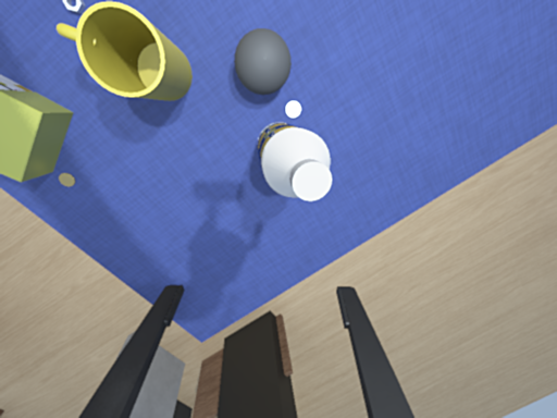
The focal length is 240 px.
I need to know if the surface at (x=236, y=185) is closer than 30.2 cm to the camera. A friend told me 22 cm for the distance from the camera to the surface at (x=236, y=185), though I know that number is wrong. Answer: no
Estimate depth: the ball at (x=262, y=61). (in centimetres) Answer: Somewhere near 24.9 cm.
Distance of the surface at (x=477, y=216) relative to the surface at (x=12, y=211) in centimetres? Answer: Close to 275.1 cm.
